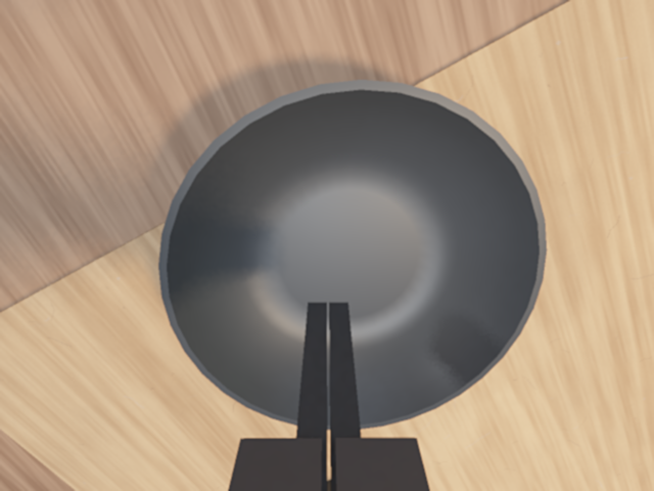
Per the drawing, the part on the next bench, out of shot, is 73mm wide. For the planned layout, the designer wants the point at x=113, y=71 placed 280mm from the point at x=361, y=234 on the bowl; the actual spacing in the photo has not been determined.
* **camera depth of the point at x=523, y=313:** 169mm
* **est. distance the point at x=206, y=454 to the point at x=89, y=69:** 212mm
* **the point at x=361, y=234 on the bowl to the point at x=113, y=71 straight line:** 122mm
